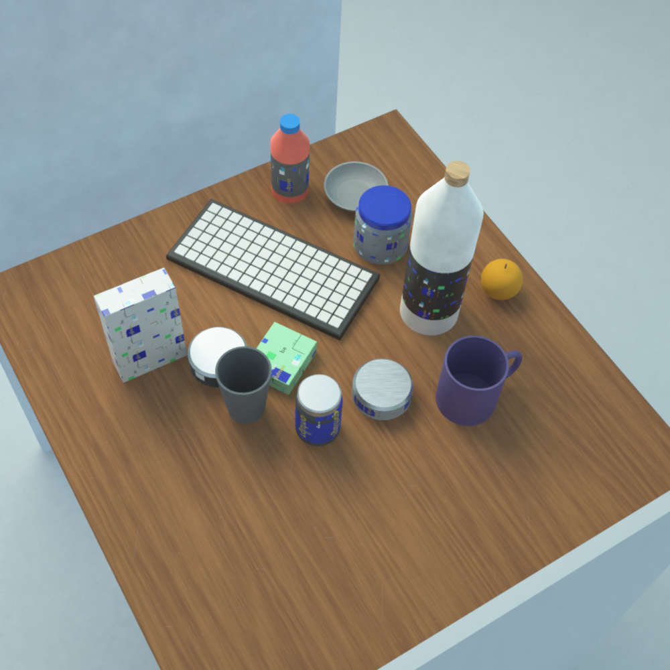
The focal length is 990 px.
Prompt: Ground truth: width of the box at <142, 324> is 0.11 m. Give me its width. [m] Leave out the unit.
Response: 0.11

